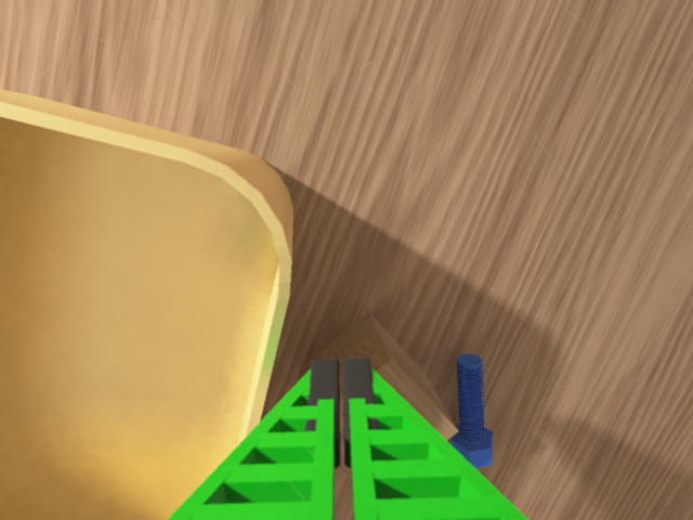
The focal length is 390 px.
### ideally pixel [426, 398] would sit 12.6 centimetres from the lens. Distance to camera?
Approximately 14.6 centimetres

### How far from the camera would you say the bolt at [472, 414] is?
Approximately 18.6 centimetres

